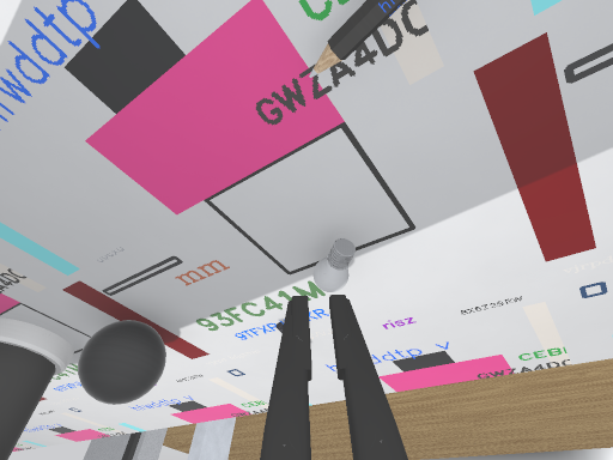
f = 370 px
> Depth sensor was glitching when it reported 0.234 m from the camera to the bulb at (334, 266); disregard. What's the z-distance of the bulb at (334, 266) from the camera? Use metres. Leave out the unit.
0.223
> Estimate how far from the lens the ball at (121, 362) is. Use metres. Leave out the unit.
0.284
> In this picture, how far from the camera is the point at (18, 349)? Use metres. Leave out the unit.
0.342
